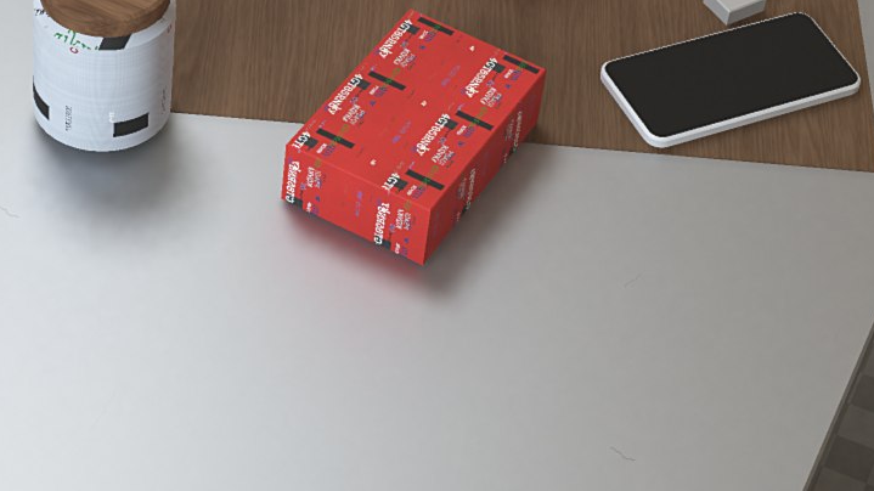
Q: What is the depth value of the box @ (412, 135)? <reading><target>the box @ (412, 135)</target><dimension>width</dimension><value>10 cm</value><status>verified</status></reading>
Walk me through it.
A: Real span = 10.0 cm, as given
Endpoints: (345, 79), (483, 189)
Span in the image = sqrt((483 - 345)^2 + (189 - 79)^2) = 176 px
Focal length: about 2630 px
Depth = focal length * real span / span in the image = 2630 * 10.0 / 176 = 149.4 cm
